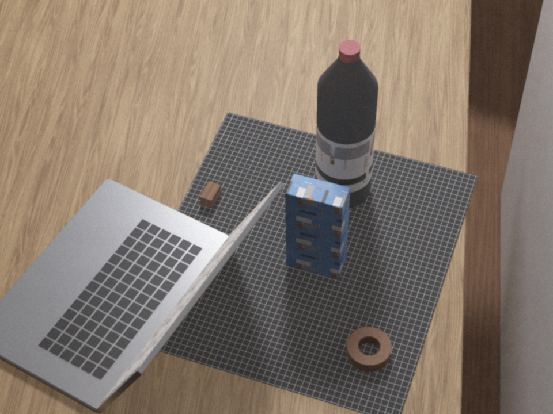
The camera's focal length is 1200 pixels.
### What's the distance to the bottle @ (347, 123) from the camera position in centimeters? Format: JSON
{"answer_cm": 171}

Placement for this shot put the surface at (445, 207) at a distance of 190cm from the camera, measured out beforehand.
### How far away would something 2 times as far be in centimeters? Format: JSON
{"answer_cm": 380}

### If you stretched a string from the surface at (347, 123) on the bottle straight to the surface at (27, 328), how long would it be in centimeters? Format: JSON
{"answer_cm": 56}

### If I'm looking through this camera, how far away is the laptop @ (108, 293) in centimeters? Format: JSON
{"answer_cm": 179}

